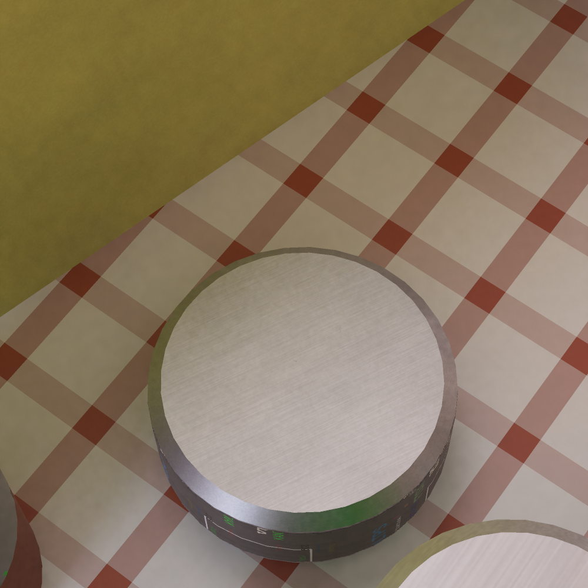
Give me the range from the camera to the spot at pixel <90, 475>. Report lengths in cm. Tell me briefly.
The spot at pixel <90, 475> sits about 43.7 cm away.
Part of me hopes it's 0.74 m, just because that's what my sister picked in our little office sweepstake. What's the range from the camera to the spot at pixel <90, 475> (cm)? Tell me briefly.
I'd say 43.7 cm.
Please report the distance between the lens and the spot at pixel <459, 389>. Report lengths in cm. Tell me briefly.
Roughly 44.8 cm.
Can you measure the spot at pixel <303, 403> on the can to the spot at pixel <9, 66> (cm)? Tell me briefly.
About 11.7 cm.
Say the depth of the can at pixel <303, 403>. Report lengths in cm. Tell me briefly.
Approximately 40.9 cm.
